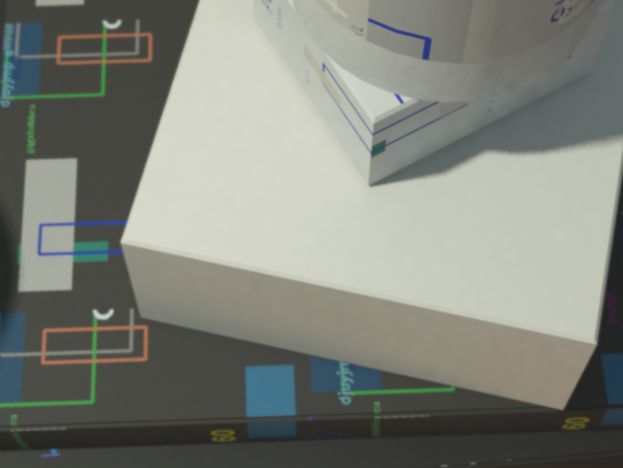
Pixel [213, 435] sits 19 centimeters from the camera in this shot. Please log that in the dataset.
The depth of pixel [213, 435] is 19 centimeters.
